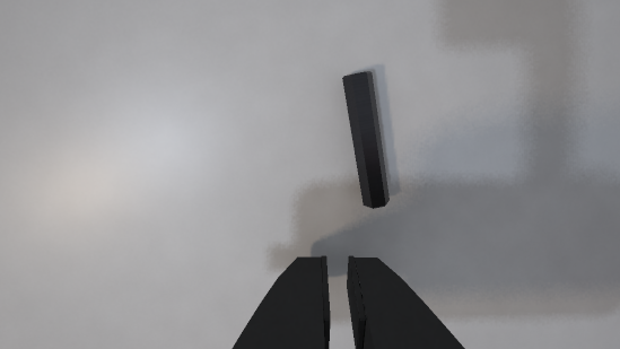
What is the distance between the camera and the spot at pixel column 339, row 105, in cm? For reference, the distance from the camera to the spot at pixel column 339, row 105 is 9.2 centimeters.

9.2 centimeters

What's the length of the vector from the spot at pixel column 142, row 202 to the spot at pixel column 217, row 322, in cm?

4.6 centimeters

